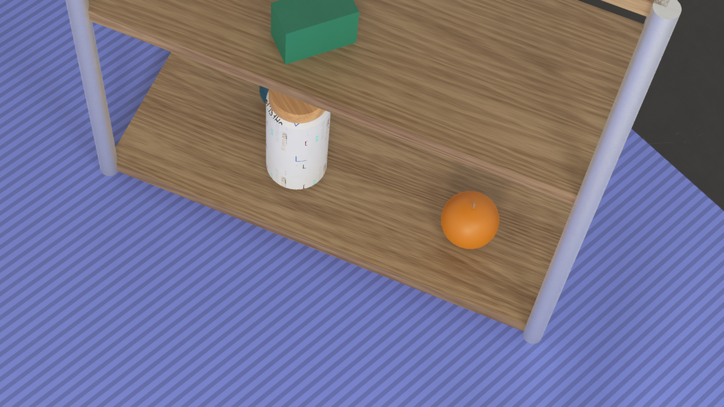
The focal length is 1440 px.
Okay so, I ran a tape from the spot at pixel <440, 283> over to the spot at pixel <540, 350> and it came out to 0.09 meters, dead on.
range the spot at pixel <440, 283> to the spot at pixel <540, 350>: 0.09 meters.
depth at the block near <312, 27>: 0.91 meters.
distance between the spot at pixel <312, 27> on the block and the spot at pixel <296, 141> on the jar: 0.16 meters.
